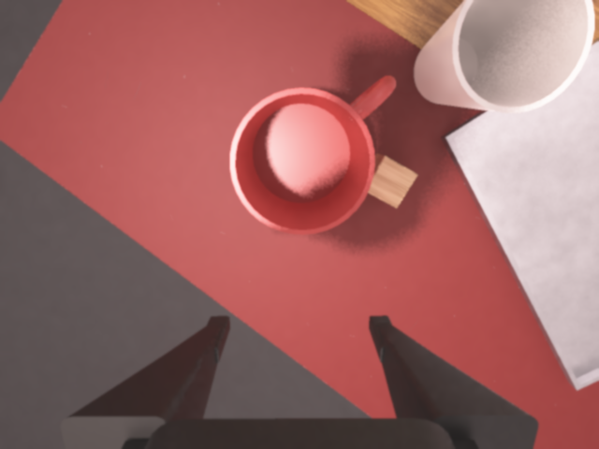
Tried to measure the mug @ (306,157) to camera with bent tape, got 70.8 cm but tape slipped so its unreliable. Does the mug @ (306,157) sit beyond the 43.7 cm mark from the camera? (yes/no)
No
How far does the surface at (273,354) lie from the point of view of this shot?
144 cm
